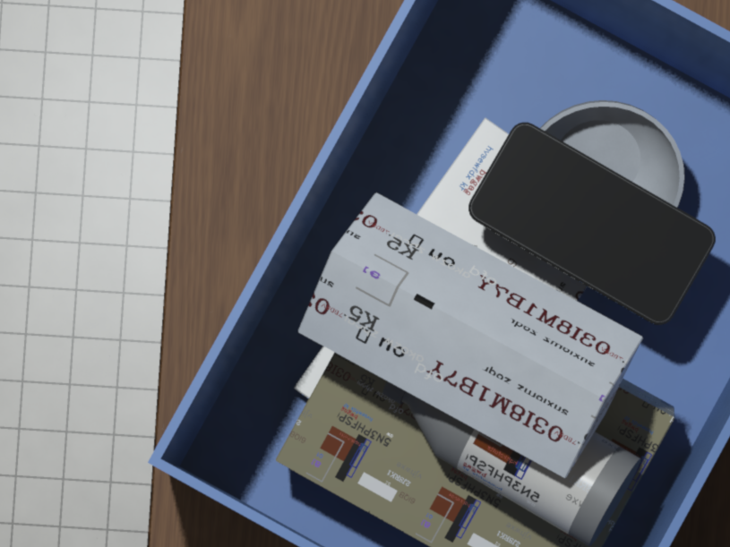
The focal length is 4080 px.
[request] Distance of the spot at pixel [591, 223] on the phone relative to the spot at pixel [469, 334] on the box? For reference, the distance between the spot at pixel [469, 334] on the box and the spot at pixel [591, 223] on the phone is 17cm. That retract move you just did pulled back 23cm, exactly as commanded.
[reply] 17cm.
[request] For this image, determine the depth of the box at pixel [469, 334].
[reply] 247cm.
